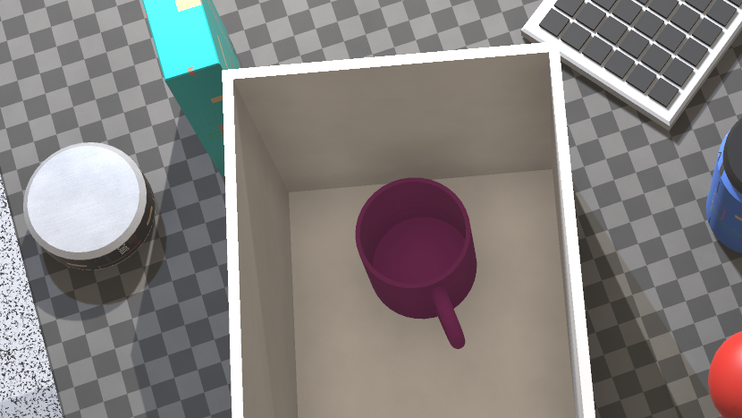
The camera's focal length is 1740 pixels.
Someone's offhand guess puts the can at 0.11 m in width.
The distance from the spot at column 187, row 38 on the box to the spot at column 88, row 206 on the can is 0.19 m.
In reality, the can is 0.09 m wide.
